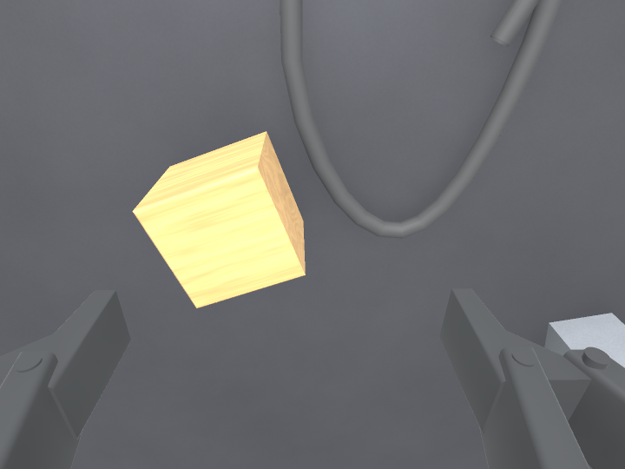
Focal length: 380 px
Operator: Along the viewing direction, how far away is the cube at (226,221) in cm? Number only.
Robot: 10.9
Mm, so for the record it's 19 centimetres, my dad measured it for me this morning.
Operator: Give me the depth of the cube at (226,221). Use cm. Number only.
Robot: 19
